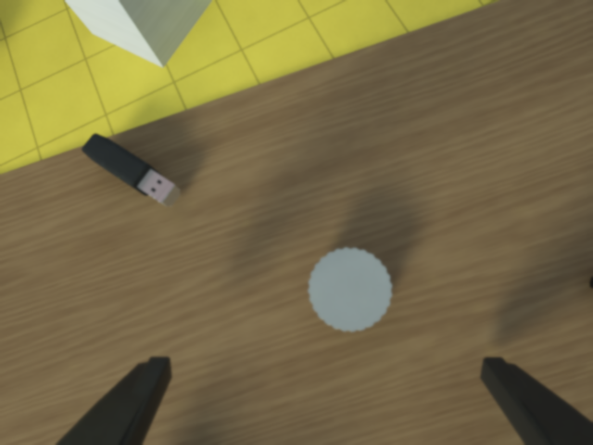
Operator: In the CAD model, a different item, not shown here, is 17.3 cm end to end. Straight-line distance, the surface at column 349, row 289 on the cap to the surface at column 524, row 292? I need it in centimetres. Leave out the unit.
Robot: 5.8
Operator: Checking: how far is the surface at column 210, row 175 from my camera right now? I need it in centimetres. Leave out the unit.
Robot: 15.4
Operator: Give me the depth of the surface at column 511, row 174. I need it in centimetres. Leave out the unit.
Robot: 14.1
